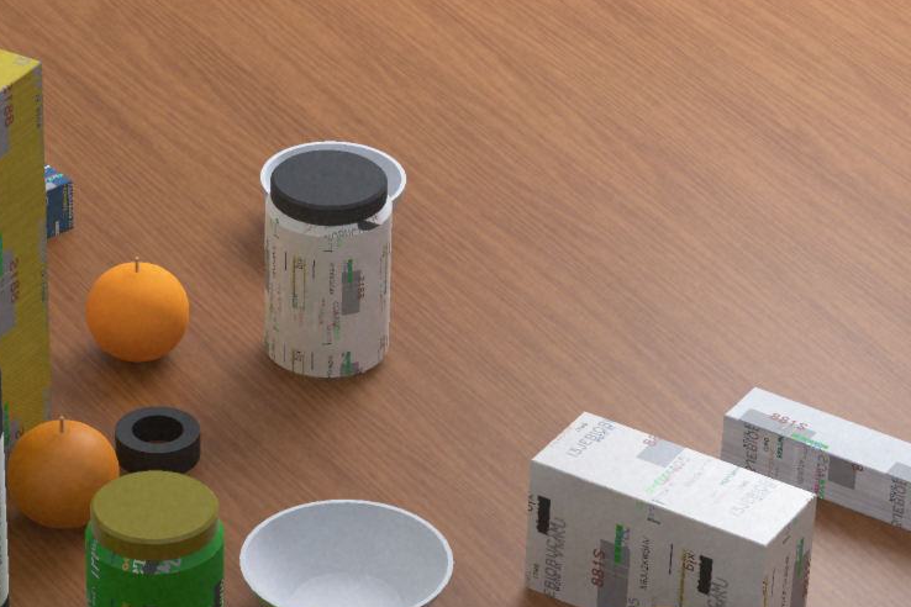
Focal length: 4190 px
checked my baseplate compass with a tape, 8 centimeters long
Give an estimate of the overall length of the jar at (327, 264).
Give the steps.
Depth ≈ 266.6 cm
Edge pixels: (325, 379), (330, 151)
Apparent span = √((330 − 325)² + (379 − 151)²) = 228 px
Actual span = depth × apparent span ÷ focal length = 266.6 × 228 ÷ 4190 = 14.5 cm
